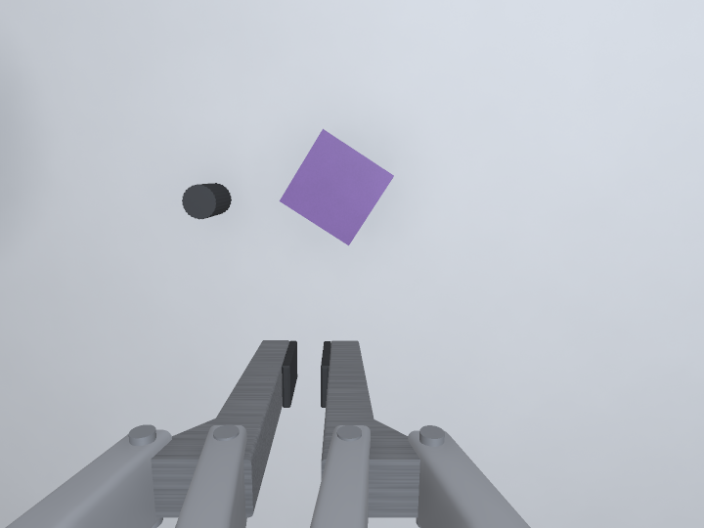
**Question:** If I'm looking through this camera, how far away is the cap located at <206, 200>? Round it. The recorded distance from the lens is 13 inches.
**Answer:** 13 inches

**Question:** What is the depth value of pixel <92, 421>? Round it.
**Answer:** 16 inches

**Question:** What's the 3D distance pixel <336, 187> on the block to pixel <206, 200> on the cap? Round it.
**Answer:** 4 inches

